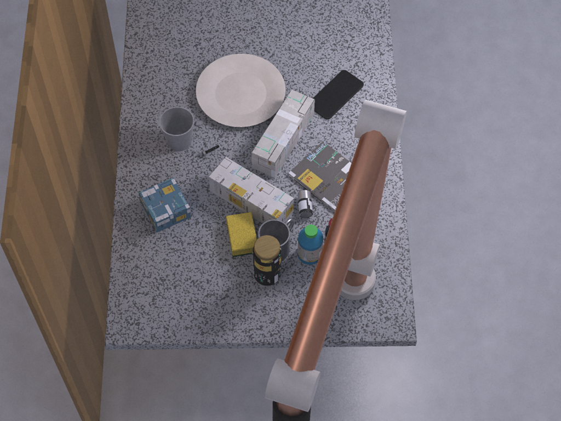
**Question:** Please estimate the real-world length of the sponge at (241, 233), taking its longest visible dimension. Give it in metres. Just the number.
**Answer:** 0.1

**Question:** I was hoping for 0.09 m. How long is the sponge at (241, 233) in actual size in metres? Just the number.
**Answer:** 0.1

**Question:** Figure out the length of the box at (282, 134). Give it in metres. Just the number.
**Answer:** 0.23

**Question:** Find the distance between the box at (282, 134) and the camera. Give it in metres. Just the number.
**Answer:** 2.8

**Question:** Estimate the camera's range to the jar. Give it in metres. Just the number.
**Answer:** 2.55

